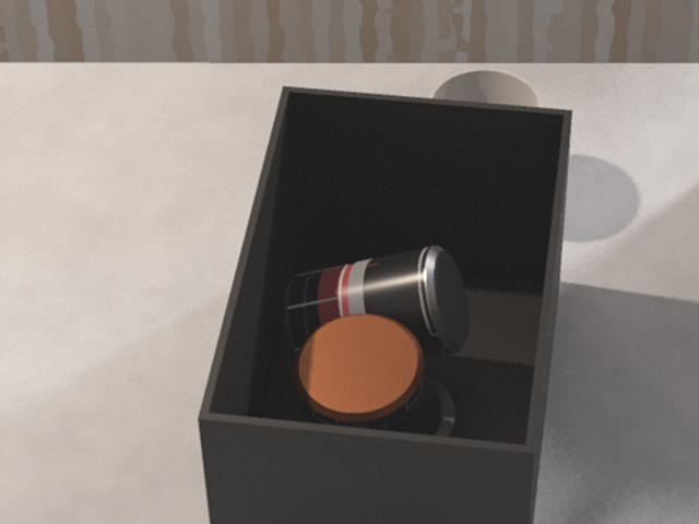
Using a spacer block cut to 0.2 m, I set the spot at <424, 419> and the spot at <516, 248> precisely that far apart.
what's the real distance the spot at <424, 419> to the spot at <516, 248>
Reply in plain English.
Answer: As the crow flies, the spot at <424, 419> to the spot at <516, 248> is 0.2 m.
